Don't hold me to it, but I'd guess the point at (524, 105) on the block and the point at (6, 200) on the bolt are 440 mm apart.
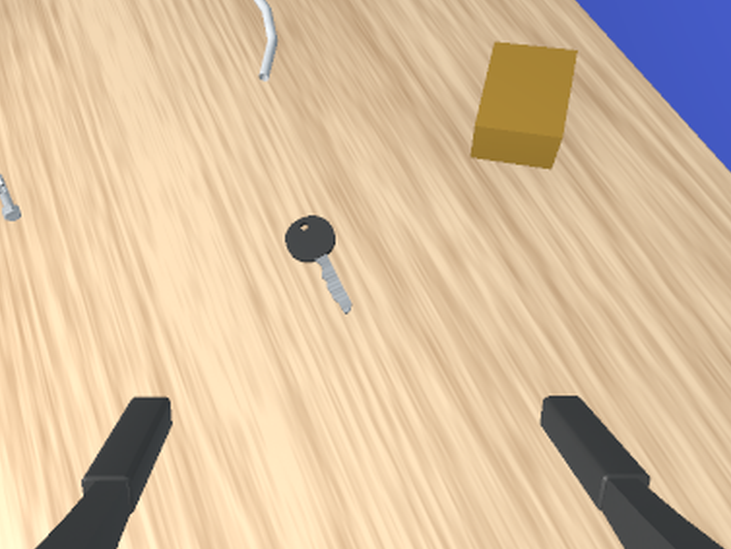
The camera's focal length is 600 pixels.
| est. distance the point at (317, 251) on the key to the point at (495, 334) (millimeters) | 88 |
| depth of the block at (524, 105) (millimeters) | 278 |
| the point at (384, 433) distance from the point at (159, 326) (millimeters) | 113 |
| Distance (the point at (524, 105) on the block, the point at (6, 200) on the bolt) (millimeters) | 257 |
